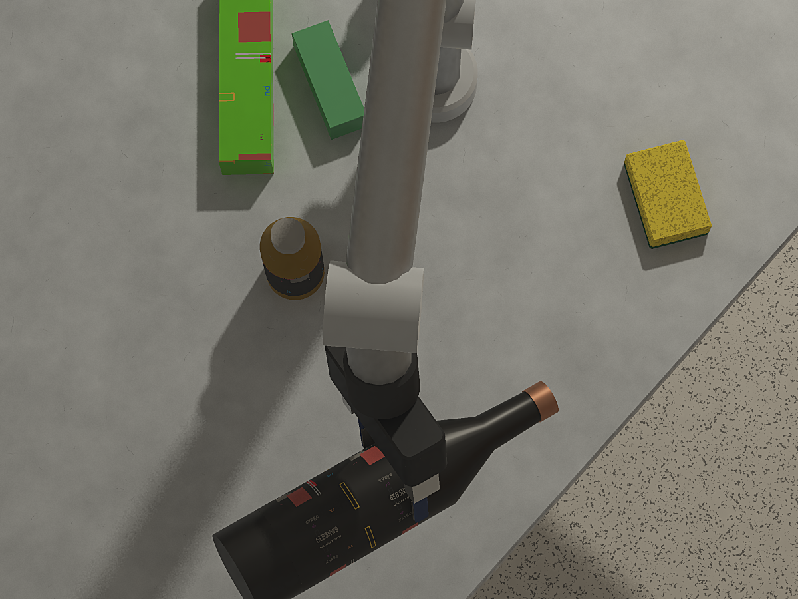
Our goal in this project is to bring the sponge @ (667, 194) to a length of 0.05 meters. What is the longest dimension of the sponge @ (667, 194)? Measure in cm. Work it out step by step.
Distance from the camera ≈ 198.1 cm
Opposite edges: (653, 148), (681, 241)
Apparent size = √((681 - 653)² + (241 - 148)²) = 97 px
Focal length ≈ 2120 px
Physical size = distance from the camera × apparent size / focal length = 198.1 × 97 / 2120 = 9.1 cm
